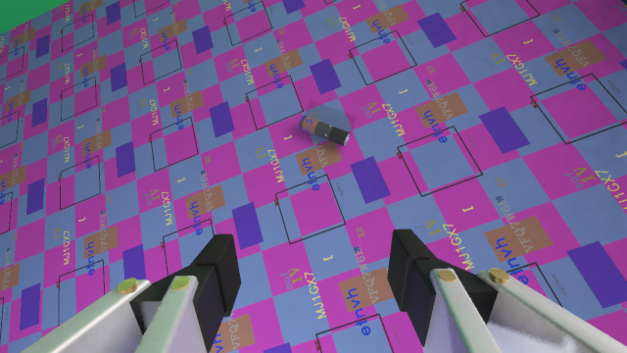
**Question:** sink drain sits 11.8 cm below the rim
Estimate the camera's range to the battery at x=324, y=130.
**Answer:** roughly 29.9 cm

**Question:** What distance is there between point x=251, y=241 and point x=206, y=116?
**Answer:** roughly 20.2 cm

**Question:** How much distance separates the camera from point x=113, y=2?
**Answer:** roughly 47.8 cm

